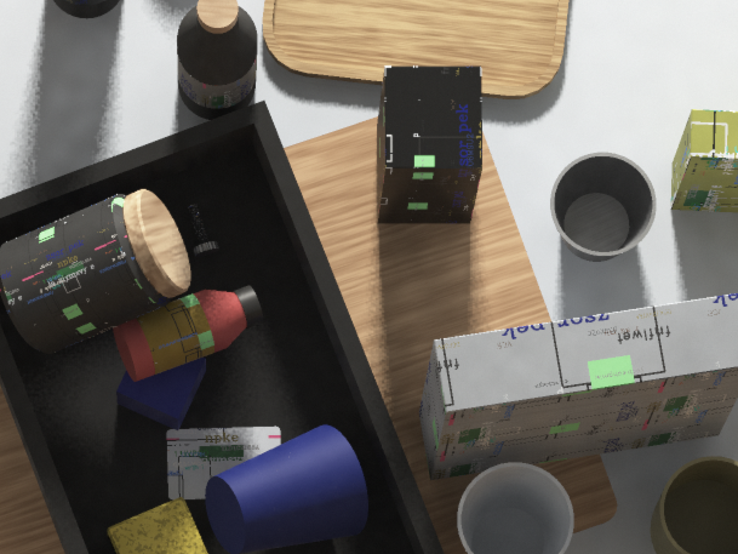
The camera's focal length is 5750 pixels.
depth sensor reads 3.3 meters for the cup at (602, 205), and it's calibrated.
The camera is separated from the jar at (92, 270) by 3.2 meters.
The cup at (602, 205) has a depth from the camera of 3.3 meters.
